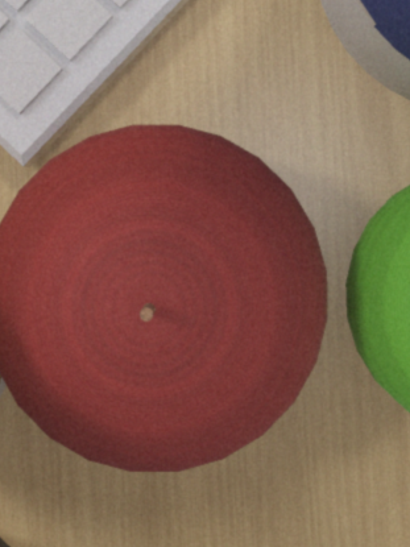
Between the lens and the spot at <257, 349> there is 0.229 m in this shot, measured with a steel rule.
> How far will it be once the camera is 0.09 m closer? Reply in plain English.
Going by the figure you gave, it's 0.139 m.
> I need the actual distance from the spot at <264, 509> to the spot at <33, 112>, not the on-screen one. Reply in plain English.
Straight line: 0.135 m.
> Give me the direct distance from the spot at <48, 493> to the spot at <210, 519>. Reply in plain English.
Straight line: 0.048 m.
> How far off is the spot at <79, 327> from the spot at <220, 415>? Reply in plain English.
Straight line: 0.038 m.
